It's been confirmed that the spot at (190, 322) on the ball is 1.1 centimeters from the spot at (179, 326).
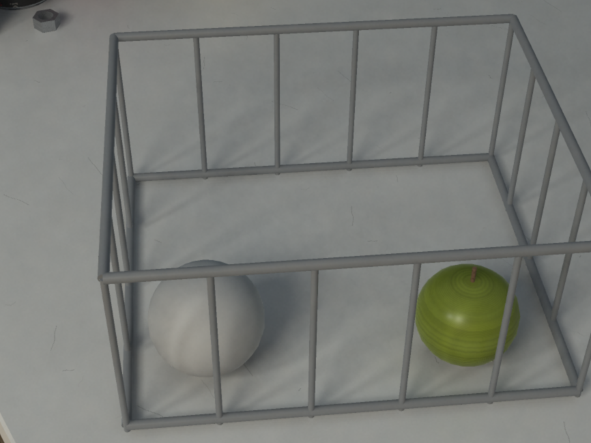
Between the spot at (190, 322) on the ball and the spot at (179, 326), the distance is 1.1 centimeters.
